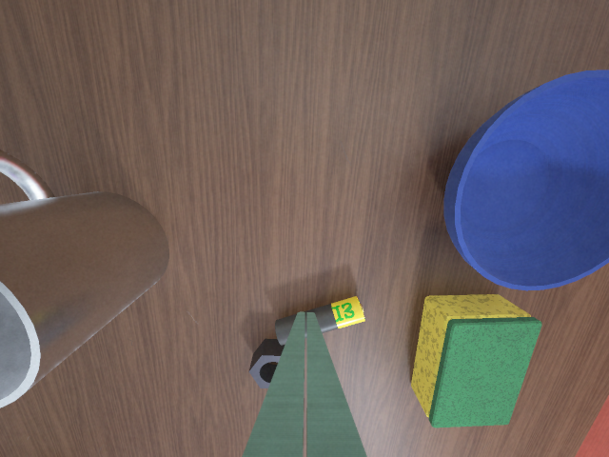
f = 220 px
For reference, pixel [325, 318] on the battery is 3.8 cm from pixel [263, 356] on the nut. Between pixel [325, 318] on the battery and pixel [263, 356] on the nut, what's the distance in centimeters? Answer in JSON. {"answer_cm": 3.8}
